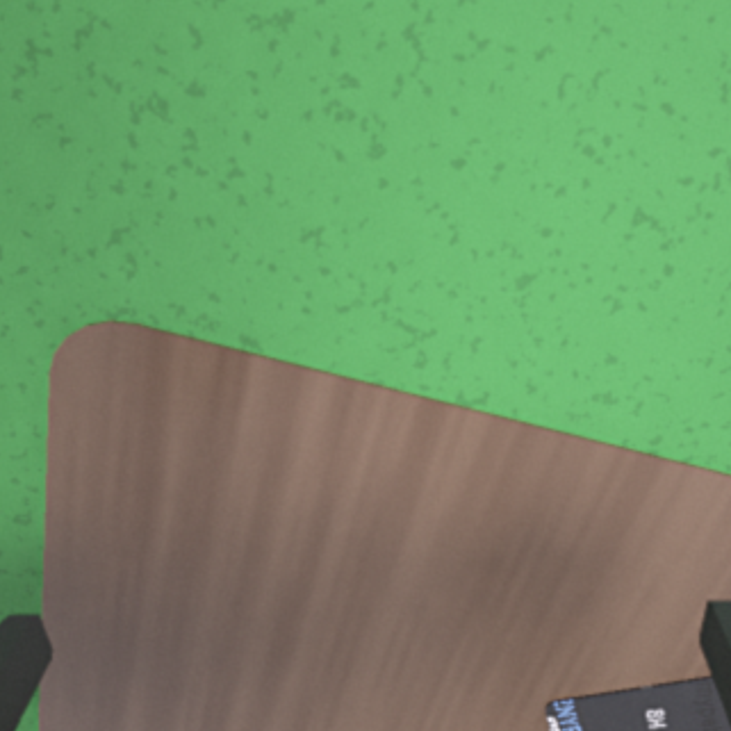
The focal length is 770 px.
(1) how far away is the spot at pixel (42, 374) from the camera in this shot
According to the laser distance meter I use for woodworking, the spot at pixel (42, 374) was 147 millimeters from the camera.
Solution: 147 millimeters
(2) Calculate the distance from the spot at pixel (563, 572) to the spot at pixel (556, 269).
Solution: 67 millimeters
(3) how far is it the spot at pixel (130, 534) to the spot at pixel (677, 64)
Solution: 133 millimeters
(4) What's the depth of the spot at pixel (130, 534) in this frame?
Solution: 162 millimeters
